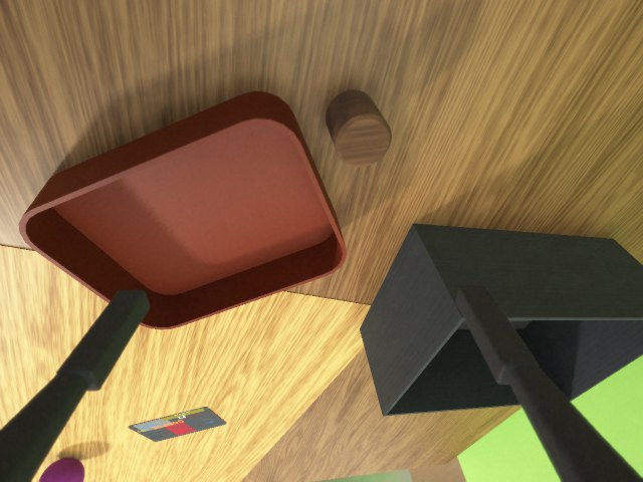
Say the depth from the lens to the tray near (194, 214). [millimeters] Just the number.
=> 191
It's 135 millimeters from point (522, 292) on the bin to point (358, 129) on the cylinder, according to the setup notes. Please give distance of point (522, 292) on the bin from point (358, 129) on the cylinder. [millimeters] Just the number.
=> 135
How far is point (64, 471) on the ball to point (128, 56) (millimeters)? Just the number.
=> 436
